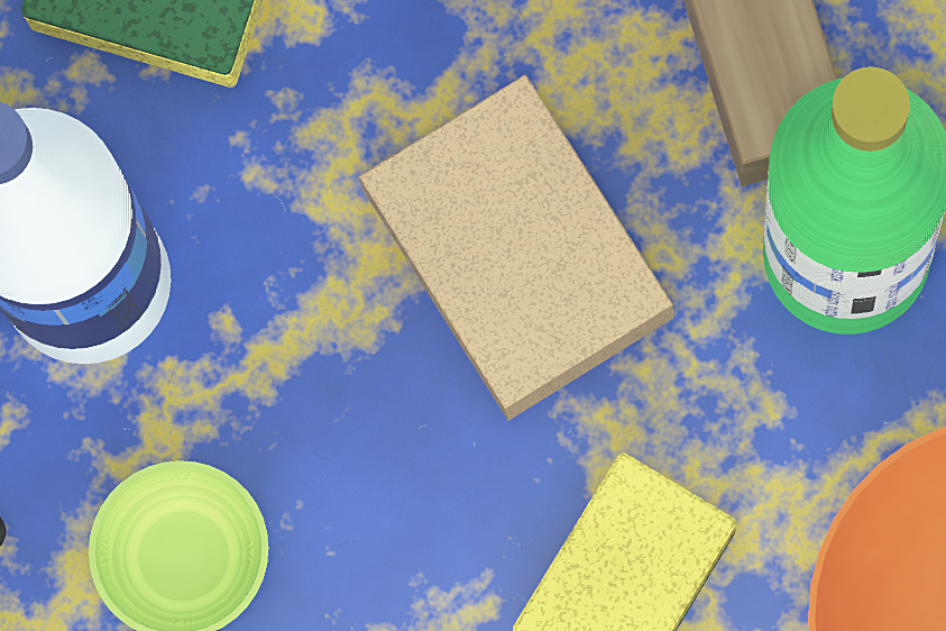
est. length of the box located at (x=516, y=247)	0.13m
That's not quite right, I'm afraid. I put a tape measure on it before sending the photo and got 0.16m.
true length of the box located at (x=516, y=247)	0.16m
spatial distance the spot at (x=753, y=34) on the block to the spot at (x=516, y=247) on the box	0.18m
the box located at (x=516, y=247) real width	0.11m
